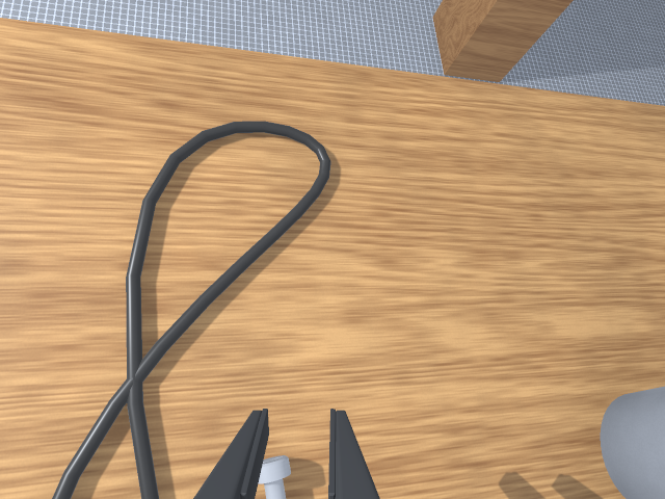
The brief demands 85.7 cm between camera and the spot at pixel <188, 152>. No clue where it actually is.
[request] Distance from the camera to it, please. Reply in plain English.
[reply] The camera is separated from the spot at pixel <188, 152> by 21.8 cm.
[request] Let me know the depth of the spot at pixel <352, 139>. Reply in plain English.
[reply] The z-distance from the camera to the spot at pixel <352, 139> is 25.3 cm.
